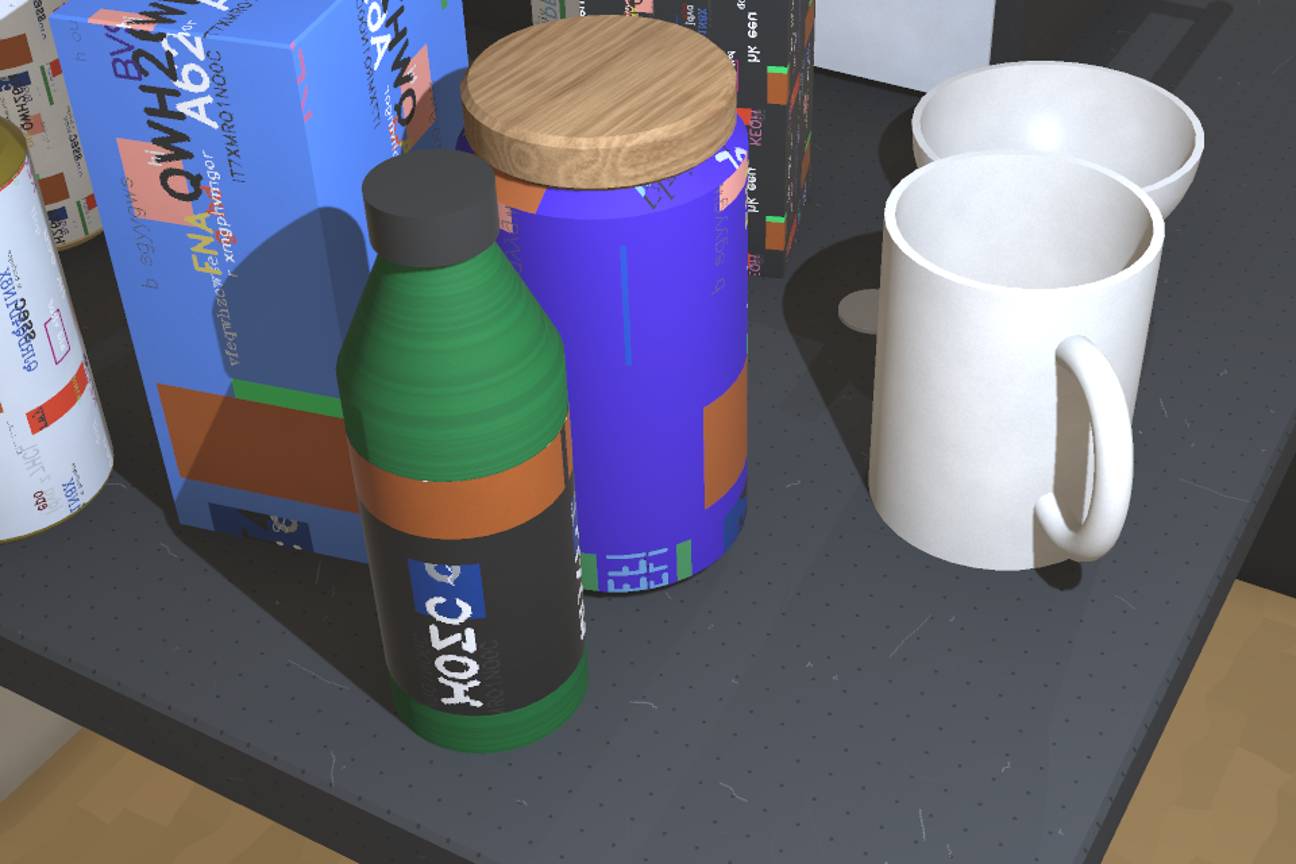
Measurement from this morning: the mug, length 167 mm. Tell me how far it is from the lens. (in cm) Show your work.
Actual size = 16.7 cm (given)
Edge pixels: (993, 569), (1031, 150)
Size in the image = √((1031 - 993)² + (569 - 150)²) = 421 px
Focal length ≈ 1780 px
Depth = focal length × actual size / size in the image = 1780 × 16.7 / 421 = 70.6 cm
